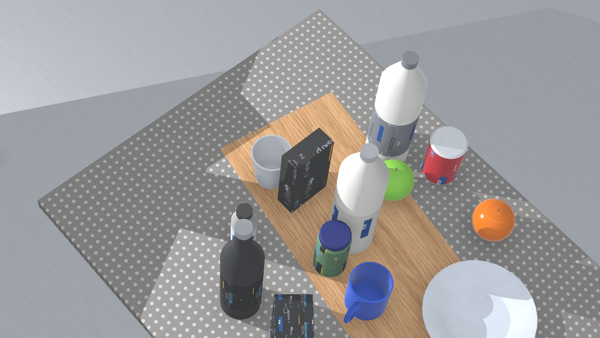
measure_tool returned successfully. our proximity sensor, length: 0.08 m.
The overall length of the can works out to 0.12 m.
